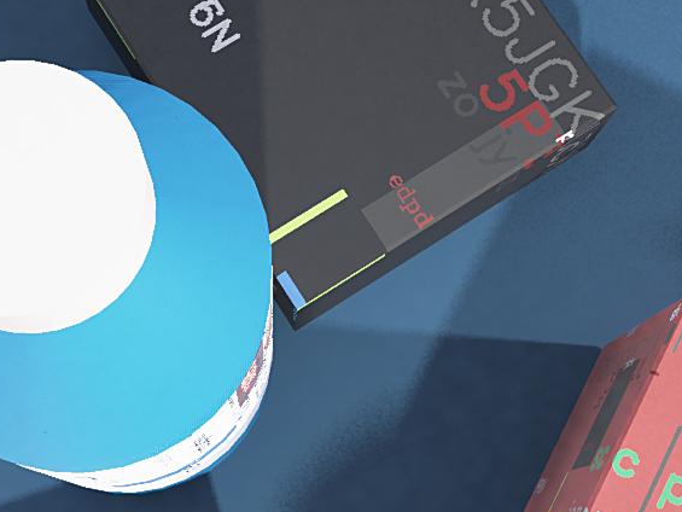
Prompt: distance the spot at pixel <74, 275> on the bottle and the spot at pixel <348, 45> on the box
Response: Approx. 13.9 cm.

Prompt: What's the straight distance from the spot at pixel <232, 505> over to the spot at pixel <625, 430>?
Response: Approx. 9.3 cm.

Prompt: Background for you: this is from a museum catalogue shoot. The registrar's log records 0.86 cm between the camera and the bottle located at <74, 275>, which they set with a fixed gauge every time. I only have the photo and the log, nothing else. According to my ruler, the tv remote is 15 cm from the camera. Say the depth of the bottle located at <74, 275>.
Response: About 15.7 cm, going by the photo. Is 0.86 cm a typo?

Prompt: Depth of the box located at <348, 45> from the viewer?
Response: Approx. 28.6 cm.

